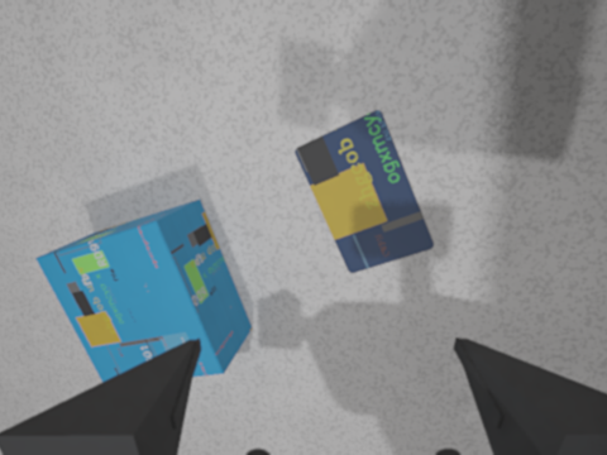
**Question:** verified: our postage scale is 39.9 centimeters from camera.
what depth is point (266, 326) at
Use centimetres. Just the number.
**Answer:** 26

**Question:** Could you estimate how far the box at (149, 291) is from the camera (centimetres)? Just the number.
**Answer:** 21

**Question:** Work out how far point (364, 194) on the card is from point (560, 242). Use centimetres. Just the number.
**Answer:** 10.6

